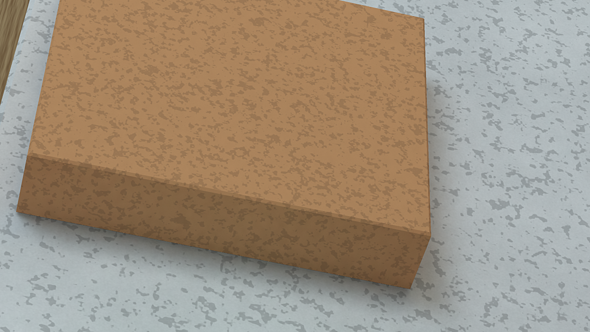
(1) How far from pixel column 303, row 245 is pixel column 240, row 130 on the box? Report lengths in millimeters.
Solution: 44 mm
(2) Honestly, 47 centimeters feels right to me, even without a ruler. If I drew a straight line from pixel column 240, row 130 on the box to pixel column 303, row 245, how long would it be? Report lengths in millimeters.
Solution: 44 mm
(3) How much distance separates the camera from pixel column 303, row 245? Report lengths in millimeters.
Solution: 613 mm
